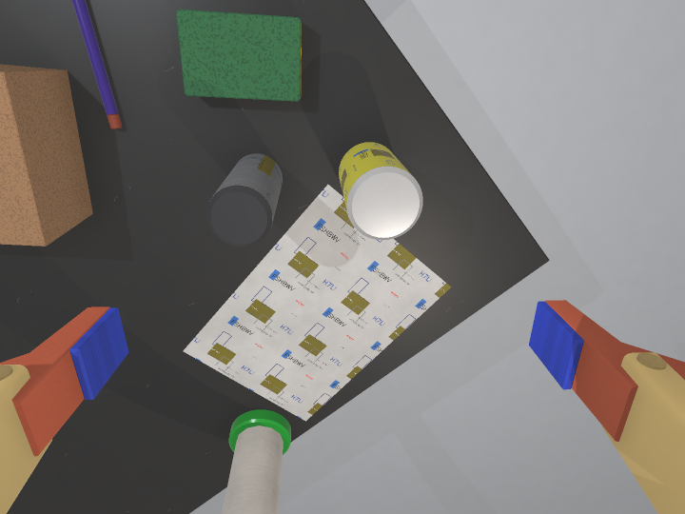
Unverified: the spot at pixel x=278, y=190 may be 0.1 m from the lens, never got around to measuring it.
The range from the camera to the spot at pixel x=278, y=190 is 0.39 m.
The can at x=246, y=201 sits 0.33 m from the camera.
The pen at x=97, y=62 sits 0.39 m from the camera.
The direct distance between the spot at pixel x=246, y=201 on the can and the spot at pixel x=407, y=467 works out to 1.98 m.
